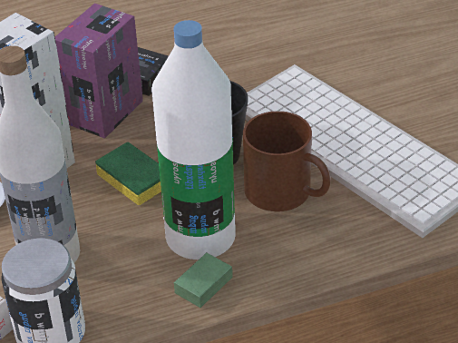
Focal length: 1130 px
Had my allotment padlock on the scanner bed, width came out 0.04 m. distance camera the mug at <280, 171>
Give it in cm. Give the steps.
Physical size ~ 9.5 cm
Endpoints: (244, 174), (311, 146)
Size in the image = sqrt((311 - 244)**2 + (174 - 146)**2) = 73 px
Depth = focal length * physical size / size in the image = 1130 * 9.5 / 73 = 147.1 cm
